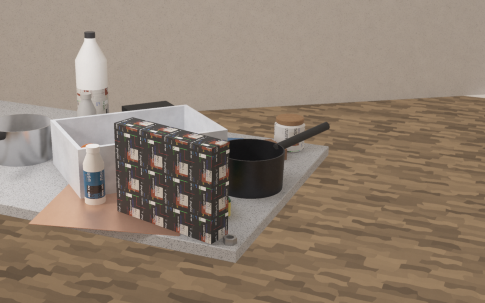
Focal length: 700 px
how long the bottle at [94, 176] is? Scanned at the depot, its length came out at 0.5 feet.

0.5 feet.

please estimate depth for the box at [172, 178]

~5.1 feet.

